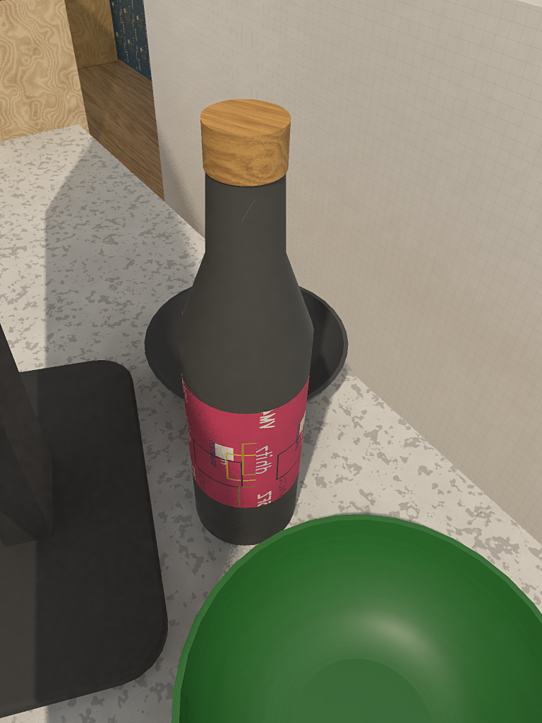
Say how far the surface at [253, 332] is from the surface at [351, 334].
approx 40 cm

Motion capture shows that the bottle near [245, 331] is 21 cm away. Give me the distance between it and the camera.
It's 21 cm.

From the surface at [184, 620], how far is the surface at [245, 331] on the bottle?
It comes to 15 cm.

